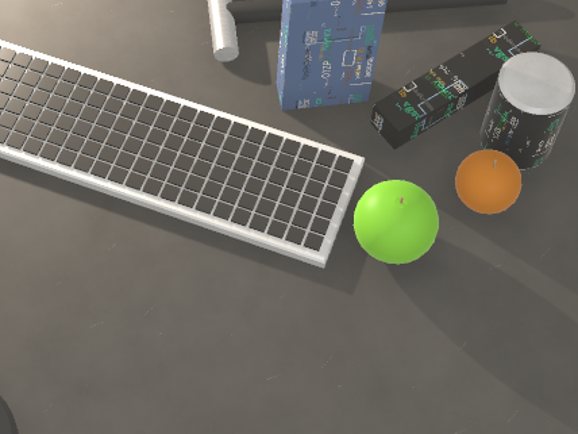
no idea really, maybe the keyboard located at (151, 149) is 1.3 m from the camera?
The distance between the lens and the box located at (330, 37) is 1.26 m.
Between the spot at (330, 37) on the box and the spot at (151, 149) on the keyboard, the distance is 0.22 m.
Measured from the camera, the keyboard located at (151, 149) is 1.31 m away.
